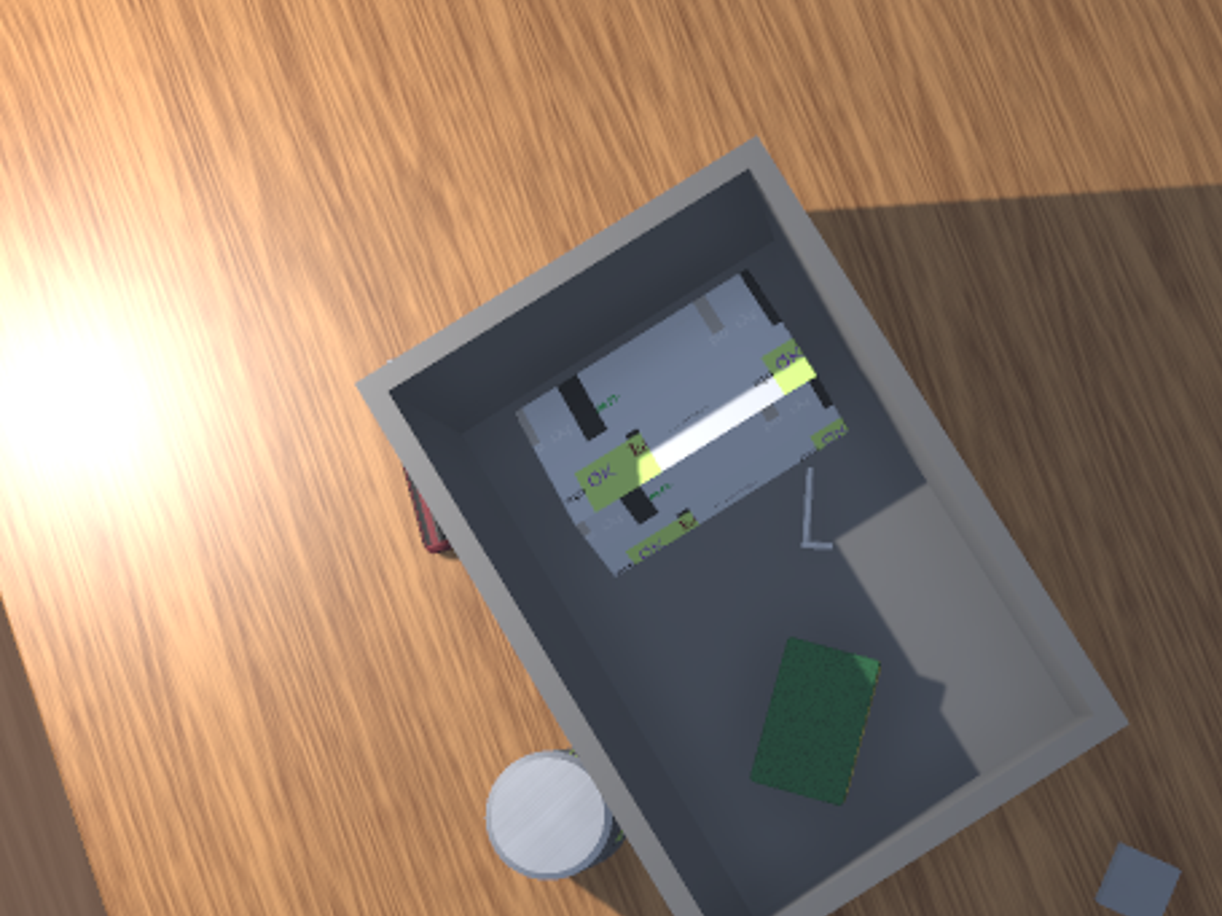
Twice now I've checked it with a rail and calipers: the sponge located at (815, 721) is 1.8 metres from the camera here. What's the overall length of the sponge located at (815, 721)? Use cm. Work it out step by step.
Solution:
Distance from the camera = 180.0 cm (given)
Endpoints: (796, 794), (835, 651)
Span in pixels = sqrt((835 - 796)^2 + (794 - 651)^2) = 148 px
Focal length: about 2560 px
Physical span = distance from the camera * span in pixels / focal length = 180.0 * 148 / 2560 = 10.4 cm
